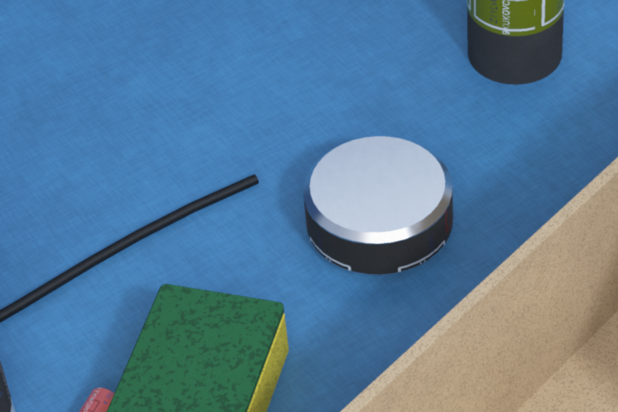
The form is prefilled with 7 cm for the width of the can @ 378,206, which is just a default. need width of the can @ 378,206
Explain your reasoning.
Distance: about 112.0 cm
Opposite edges: (304, 206), (452, 206)
Size in pixels = 452 - 304 = 148 px
Focal length: about 1980 px
True size = distance * size in pixels / focal length = 112.0 * 148 / 1980 = 8.4 cm
